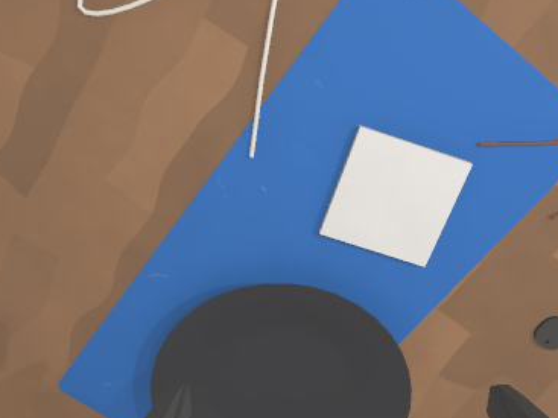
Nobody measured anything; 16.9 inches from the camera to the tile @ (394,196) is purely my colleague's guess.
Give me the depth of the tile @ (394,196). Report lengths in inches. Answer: 15.6
